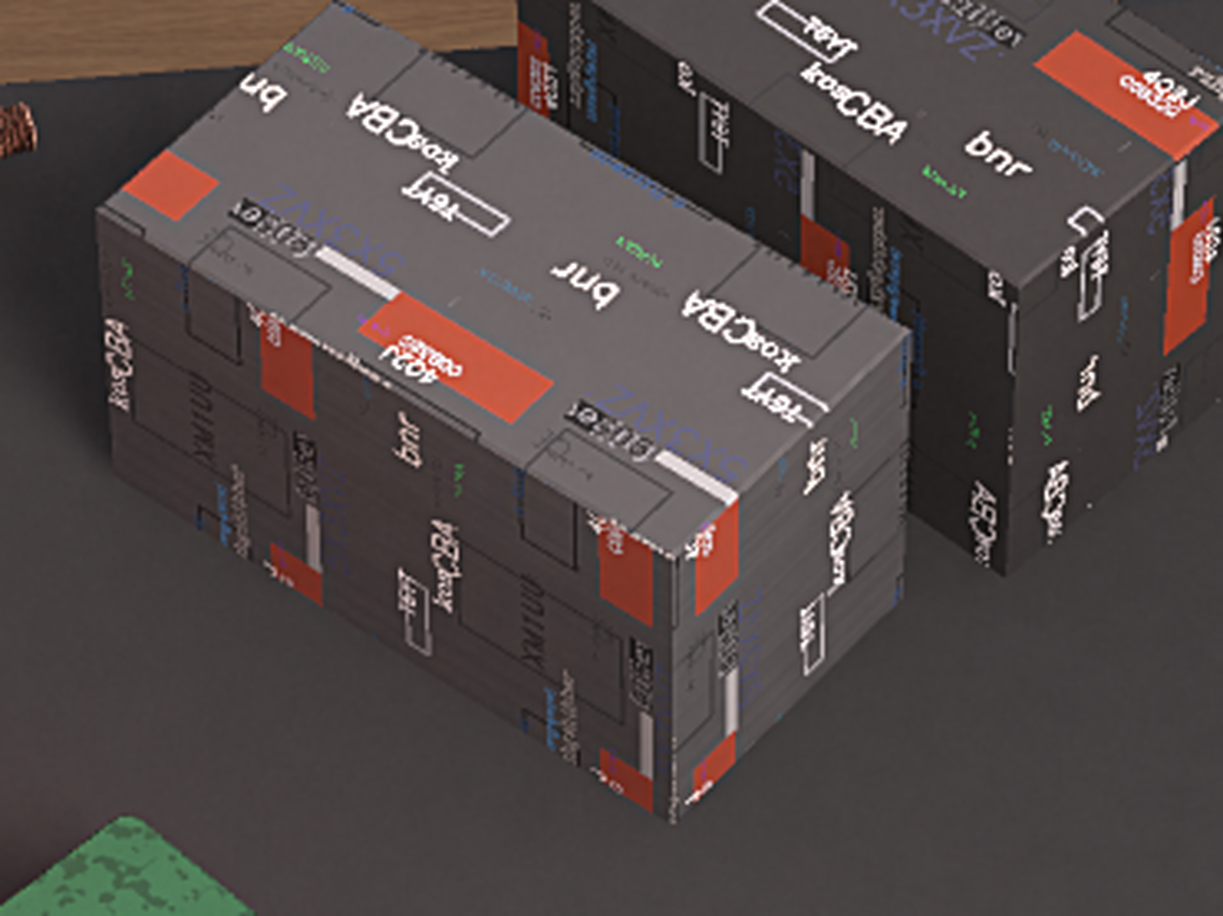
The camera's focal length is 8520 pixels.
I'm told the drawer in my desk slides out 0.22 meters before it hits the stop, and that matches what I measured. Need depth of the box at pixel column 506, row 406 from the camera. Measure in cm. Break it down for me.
Real span ≈ 15.4 cm
Edges: (143, 172), (870, 626)
Apparent span = sqrt((870 - 143)^2 + (626 - 172)^2) = 857 px
Distance from the camera = focal length * real span / apparent span = 8520 * 15.4 / 857 = 153.1 cm
